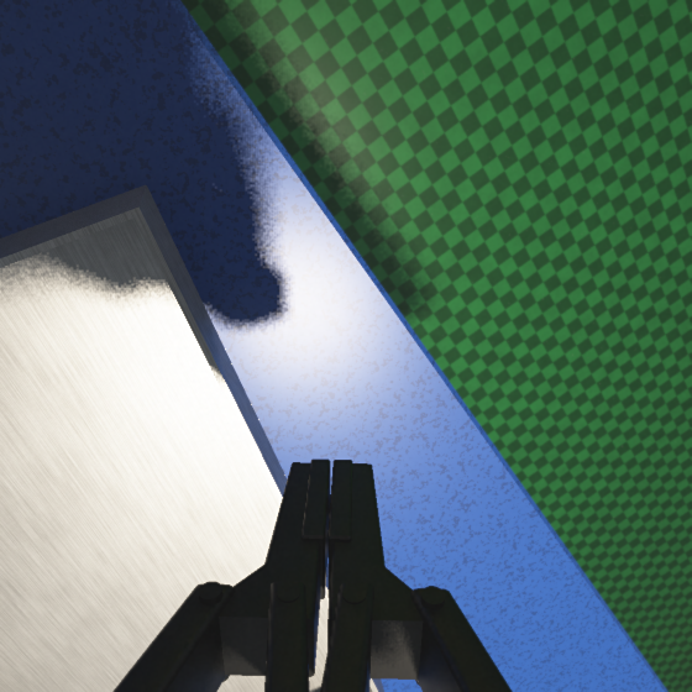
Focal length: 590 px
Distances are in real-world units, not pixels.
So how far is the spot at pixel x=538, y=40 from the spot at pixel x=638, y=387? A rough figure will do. about 81 centimetres
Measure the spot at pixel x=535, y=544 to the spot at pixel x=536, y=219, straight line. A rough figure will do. about 94 centimetres
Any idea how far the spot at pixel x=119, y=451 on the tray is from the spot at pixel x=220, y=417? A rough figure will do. about 4 centimetres
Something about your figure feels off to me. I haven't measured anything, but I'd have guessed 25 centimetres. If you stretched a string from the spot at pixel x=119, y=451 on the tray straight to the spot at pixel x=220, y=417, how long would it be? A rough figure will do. about 4 centimetres
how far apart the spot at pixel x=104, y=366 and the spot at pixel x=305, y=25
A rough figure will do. about 85 centimetres
